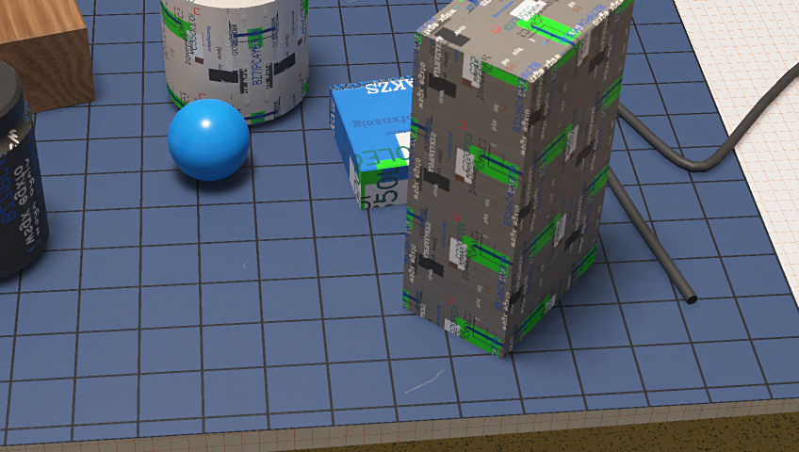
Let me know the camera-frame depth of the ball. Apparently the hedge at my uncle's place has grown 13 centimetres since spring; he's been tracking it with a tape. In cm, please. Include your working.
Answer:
True span ≈ 4.1 cm
Opposite edges: (168, 139), (249, 139)
Span in the image = 249 − 168 = 81 px
Focal length ≈ 1640 px
Depth = focal length × true span ÷ span in the image = 1640 × 4.1 ÷ 81 = 83.0 cm
